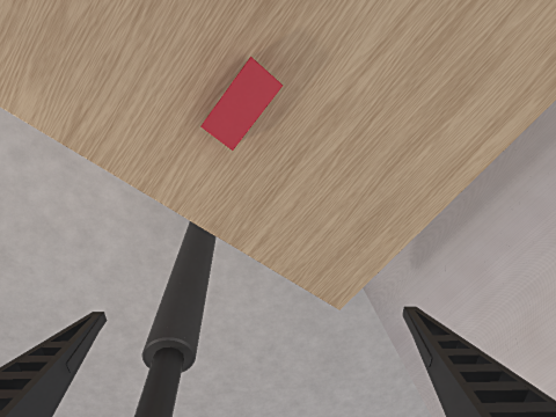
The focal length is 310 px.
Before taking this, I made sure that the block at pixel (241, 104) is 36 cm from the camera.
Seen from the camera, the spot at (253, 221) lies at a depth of 46.5 cm.
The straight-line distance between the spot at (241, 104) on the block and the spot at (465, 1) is 29.6 cm.
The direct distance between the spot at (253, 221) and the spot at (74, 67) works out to 28.9 cm.
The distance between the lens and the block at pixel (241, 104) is 36 cm.
